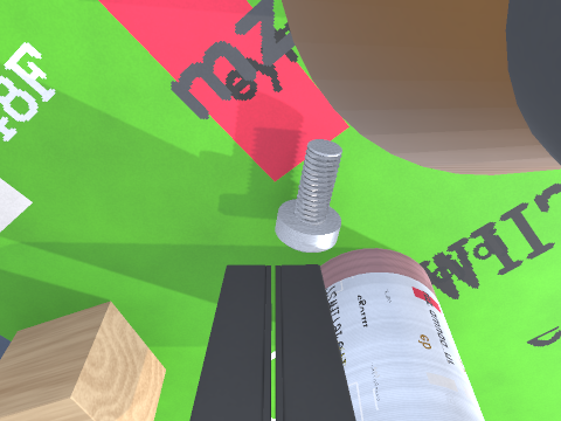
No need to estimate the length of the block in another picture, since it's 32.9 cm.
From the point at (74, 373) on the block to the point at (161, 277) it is 4.7 cm.
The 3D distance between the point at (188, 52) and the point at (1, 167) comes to 8.1 cm.
